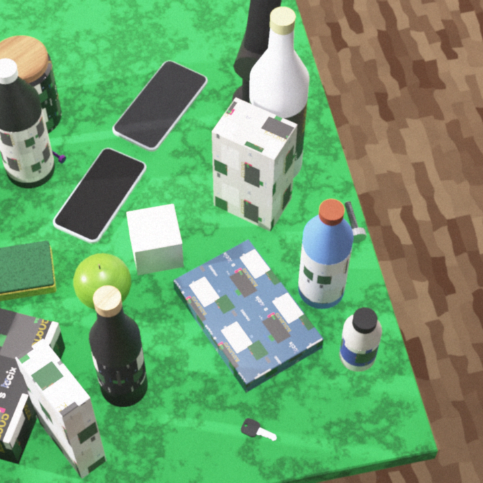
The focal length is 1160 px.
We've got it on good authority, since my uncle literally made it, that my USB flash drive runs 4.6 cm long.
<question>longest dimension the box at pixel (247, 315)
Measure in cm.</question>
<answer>18</answer>
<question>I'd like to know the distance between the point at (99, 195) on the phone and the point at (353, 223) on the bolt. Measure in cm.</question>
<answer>35</answer>
